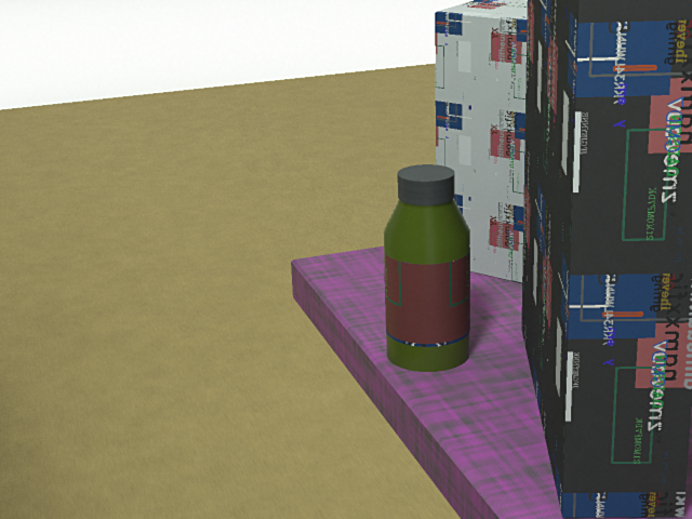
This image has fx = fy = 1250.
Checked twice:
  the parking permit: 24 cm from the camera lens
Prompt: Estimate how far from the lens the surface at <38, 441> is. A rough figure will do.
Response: 231 cm

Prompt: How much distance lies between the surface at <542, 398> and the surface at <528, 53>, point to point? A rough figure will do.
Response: 18 cm

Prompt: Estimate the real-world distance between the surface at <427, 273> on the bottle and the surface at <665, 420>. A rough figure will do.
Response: 17 cm

